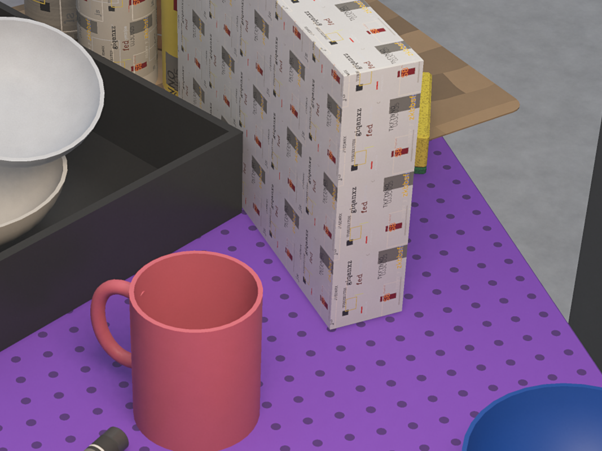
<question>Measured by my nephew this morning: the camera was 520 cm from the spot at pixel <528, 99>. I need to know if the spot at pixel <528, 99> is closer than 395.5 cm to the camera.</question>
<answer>Nope</answer>
